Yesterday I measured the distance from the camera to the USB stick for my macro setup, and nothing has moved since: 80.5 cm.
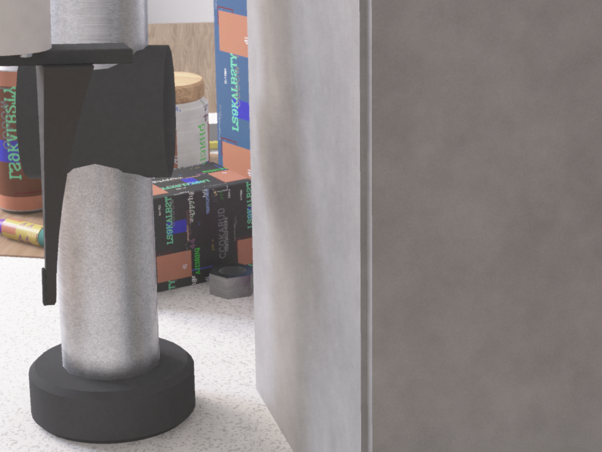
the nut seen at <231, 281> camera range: 130.6 cm
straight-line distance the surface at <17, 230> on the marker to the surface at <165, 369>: 38.8 cm
